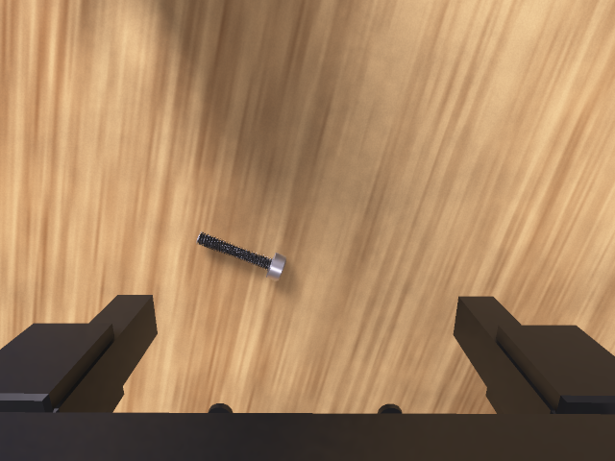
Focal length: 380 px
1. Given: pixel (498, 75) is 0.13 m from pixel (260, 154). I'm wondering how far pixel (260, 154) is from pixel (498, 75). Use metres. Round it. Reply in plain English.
It comes to 0.13 m.
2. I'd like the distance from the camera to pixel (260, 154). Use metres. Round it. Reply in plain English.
The camera is 0.21 m from pixel (260, 154).
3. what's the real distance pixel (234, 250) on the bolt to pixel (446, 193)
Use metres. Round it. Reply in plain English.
I get 0.12 m.
